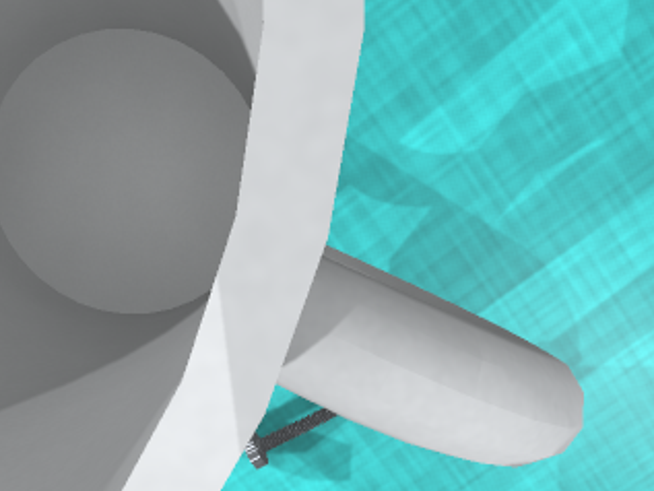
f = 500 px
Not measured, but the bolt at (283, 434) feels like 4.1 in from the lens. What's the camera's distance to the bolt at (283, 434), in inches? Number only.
4.8
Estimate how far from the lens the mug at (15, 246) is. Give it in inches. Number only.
4.4
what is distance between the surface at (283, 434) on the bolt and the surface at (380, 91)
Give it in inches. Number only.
3.4
